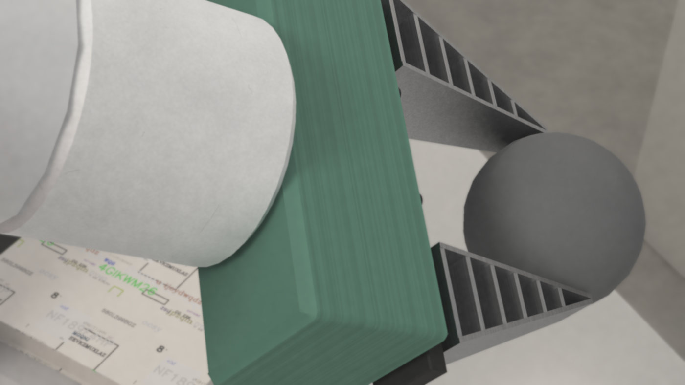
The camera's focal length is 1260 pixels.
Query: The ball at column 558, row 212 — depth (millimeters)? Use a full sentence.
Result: Relative to the camera, the ball at column 558, row 212 sits at a depth of 370 millimeters.
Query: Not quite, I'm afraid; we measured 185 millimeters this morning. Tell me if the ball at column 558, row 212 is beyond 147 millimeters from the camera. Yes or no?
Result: Yes
